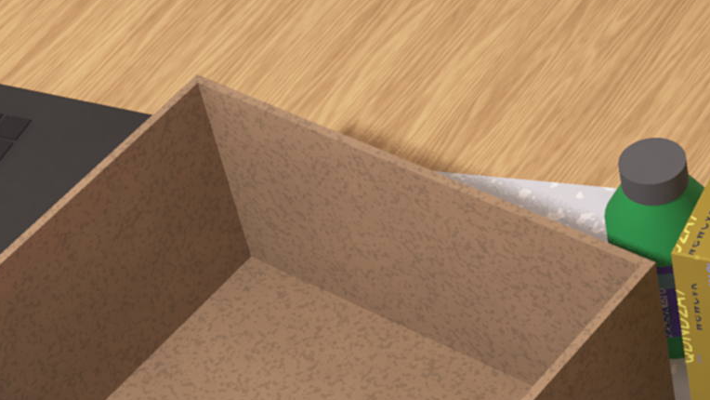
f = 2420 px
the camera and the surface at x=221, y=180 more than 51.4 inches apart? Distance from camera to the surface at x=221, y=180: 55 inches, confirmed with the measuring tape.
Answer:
yes
